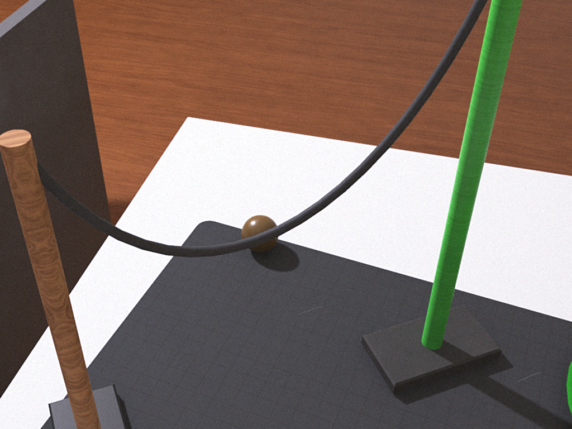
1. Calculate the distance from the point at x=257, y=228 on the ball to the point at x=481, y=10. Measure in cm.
39.3 centimeters.
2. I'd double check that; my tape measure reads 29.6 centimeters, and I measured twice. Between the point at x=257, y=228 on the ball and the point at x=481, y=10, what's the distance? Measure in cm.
29.6 centimeters.
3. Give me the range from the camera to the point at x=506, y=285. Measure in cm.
61.2 centimeters.
